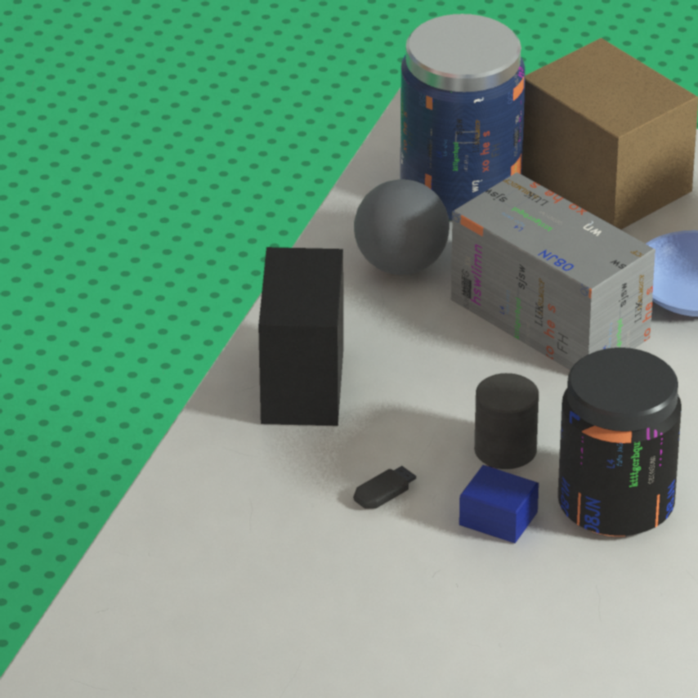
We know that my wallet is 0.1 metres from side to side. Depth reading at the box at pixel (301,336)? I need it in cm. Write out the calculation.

Physical size ~ 5.5 cm
Edge pixels: (258, 336), (343, 336)
Apparent size = 343 - 258 = 85 px
Focal length ~ 3650 px
Distance from the camera = focal length * physical size / apparent size = 3650 * 5.5 / 85 = 236.2 cm
